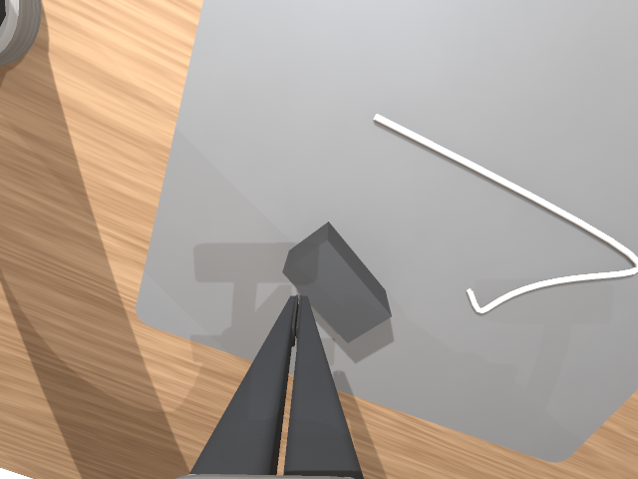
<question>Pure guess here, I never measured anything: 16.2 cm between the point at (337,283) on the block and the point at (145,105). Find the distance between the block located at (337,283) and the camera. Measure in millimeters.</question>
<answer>Roughly 246 millimeters.</answer>
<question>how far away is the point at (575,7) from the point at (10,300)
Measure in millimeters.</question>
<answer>Roughly 475 millimeters.</answer>
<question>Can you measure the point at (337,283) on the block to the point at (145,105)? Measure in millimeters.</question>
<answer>Roughly 180 millimeters.</answer>
